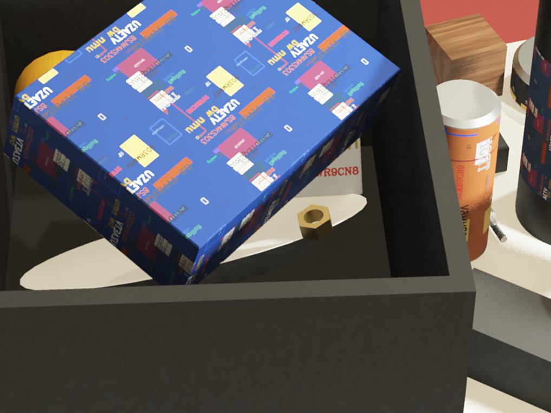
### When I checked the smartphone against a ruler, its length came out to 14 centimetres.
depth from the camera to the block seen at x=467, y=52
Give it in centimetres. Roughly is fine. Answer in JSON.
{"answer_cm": 139}

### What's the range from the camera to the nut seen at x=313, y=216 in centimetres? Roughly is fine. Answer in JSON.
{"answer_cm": 108}

